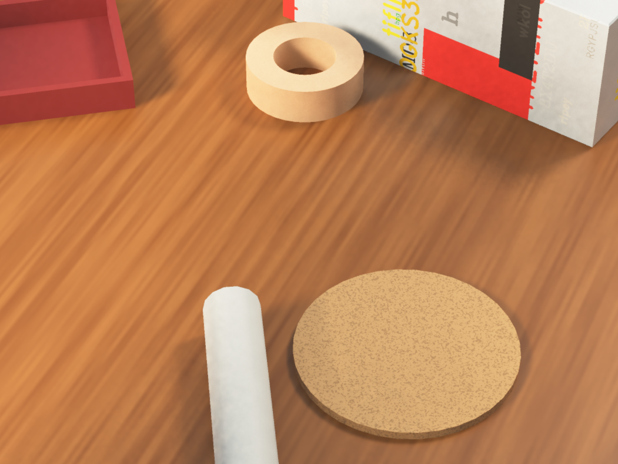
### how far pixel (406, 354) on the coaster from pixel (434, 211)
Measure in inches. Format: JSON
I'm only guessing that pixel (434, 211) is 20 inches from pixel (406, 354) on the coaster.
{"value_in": 3.9}

